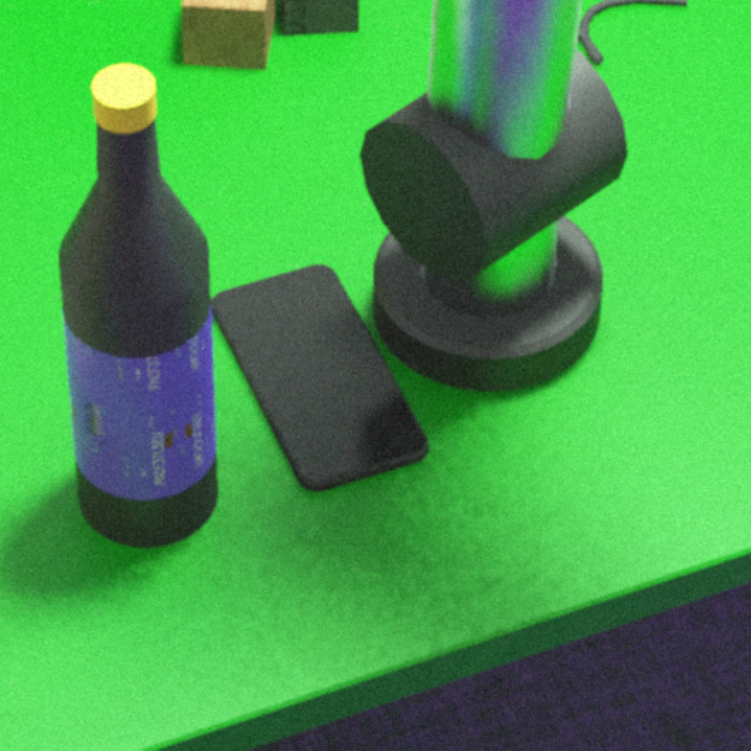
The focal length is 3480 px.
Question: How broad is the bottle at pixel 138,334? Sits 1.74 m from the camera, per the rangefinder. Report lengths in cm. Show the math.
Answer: Depth ~ 174.0 cm (as stated)
Opposite edges: (62, 309), (210, 302)
Apparent size = sqrt((210 - 62)**2 + (309 - 302)**2) = 148 px
Actual size = depth * apparent size / focal length = 174.0 * 148 / 3480 = 7.4 cm
